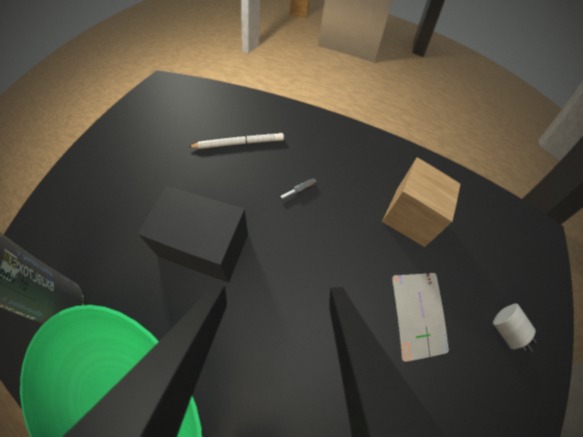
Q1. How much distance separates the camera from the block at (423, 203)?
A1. Approx. 0.229 m

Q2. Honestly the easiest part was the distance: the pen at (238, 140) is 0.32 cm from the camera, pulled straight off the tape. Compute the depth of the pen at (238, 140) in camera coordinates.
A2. About 0.317 m, going by the photo. Is 0.32 cm a typo?

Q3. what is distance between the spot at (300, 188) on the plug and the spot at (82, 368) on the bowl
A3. Approx. 0.291 m

